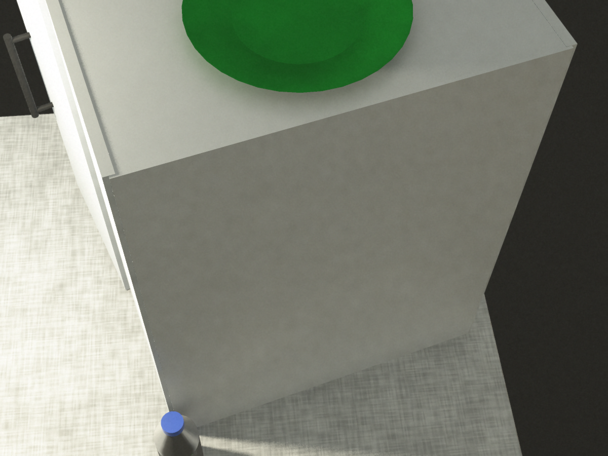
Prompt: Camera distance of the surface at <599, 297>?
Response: 247.1 centimeters.

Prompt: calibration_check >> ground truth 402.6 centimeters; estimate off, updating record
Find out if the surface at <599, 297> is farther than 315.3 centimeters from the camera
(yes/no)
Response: Yes.

